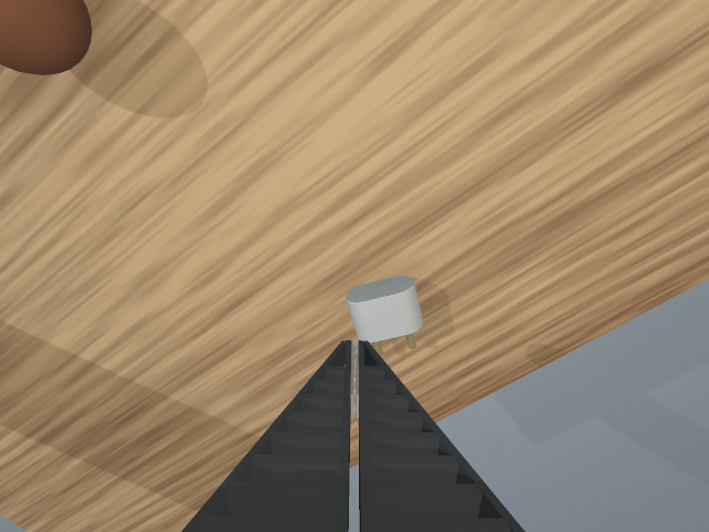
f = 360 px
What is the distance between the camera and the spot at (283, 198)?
roughly 18.1 cm
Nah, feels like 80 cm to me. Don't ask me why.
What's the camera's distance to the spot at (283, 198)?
roughly 18.1 cm
